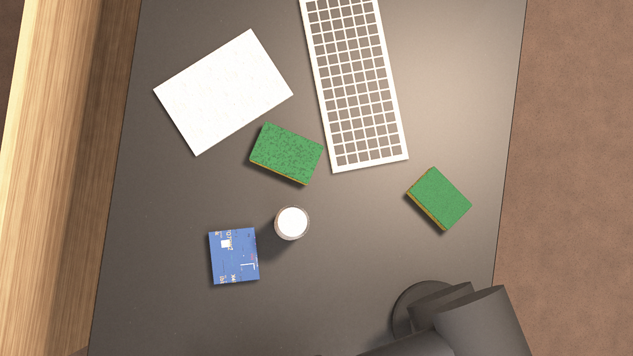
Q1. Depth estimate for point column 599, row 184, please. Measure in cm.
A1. 262 centimeters

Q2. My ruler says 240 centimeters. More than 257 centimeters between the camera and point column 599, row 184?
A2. no

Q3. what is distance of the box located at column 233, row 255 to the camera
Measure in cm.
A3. 157 centimeters

